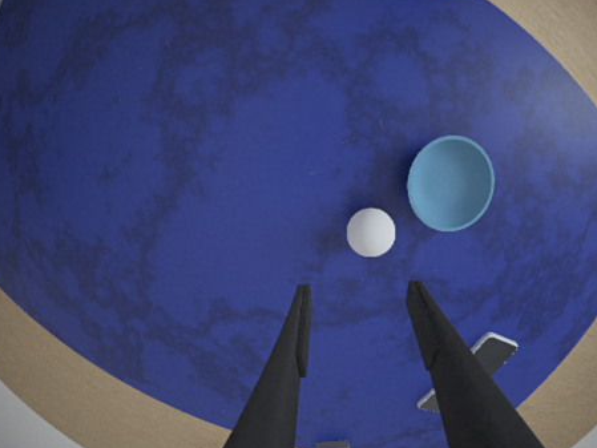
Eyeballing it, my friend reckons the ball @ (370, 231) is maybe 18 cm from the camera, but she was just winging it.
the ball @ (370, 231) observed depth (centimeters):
20.6
